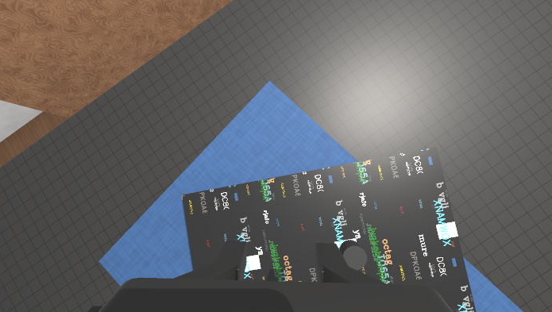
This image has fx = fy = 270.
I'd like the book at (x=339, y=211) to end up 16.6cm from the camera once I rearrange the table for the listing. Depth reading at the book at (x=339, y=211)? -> About 21.7cm
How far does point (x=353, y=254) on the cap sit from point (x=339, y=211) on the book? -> About 3.6cm
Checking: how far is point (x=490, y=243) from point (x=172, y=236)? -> About 27cm
